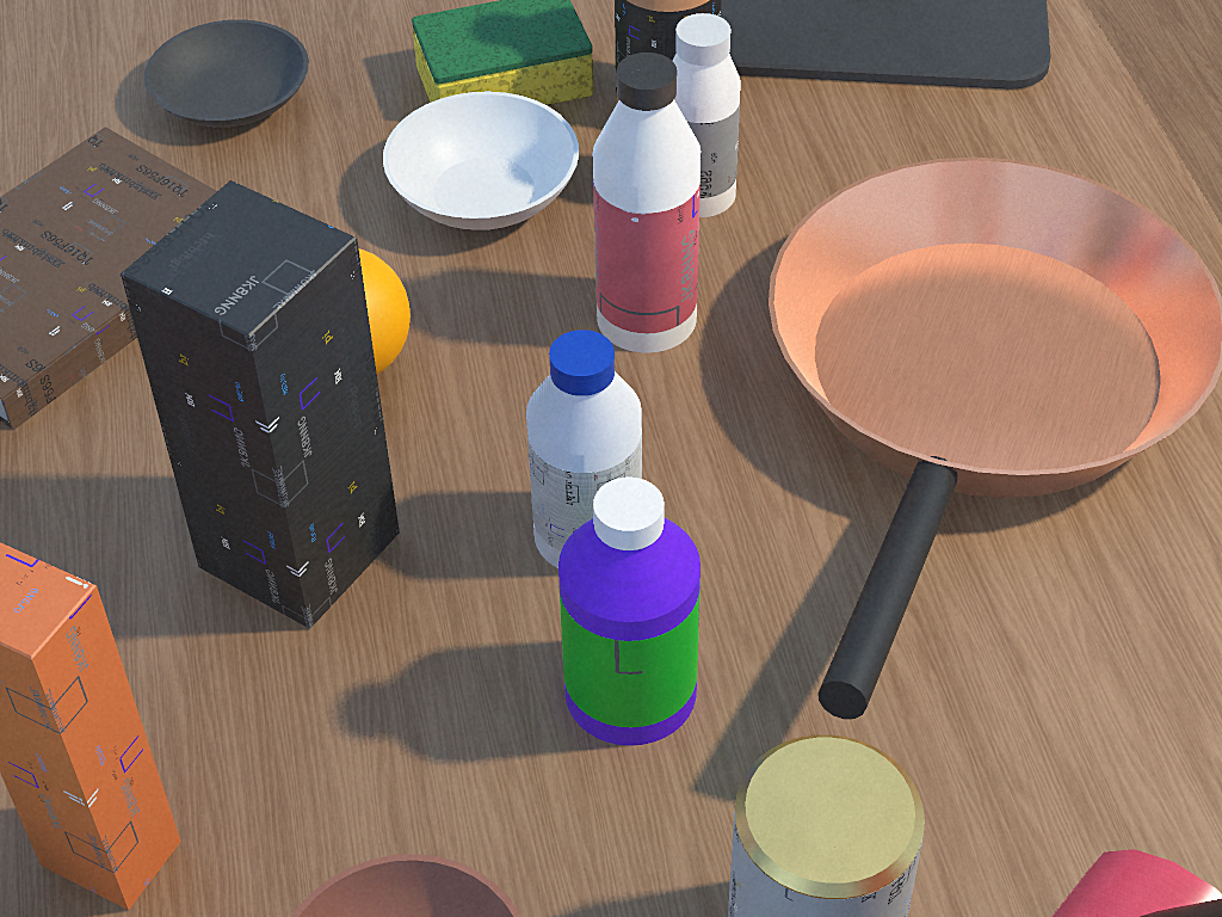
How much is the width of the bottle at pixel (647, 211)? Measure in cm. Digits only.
5.4
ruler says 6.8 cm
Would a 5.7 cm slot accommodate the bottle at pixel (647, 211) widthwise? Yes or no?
No.
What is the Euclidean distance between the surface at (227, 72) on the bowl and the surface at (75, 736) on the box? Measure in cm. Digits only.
75.6
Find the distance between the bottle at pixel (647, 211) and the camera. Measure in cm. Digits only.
130.3
